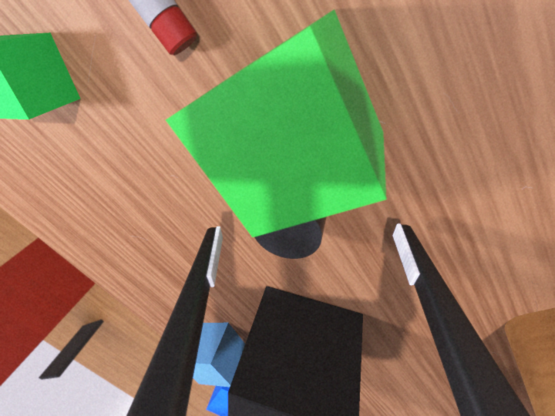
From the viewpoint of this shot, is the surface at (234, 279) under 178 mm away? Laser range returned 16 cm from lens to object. Yep
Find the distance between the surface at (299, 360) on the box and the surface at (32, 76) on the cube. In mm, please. 145 mm
